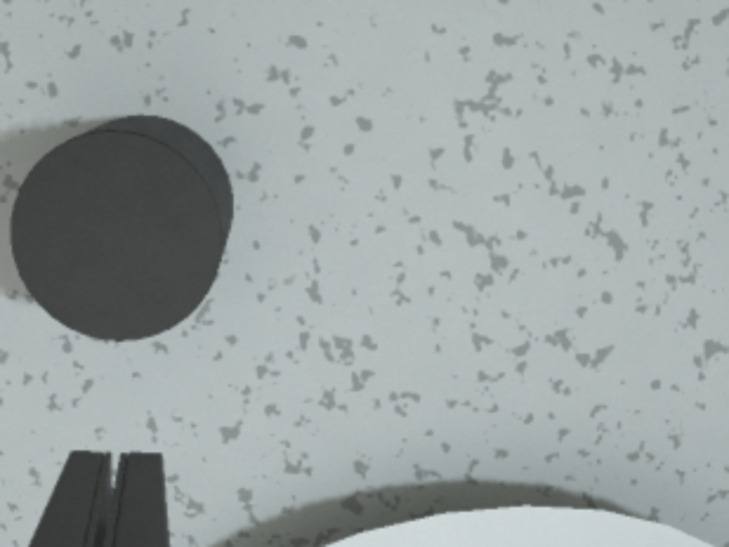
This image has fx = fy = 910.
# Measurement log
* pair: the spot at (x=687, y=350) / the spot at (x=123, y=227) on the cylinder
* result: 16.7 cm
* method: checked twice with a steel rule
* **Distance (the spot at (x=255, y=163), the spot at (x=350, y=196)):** 2.7 cm.
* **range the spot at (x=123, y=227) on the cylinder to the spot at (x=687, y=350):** 16.7 cm.
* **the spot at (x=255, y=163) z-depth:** 23.9 cm.
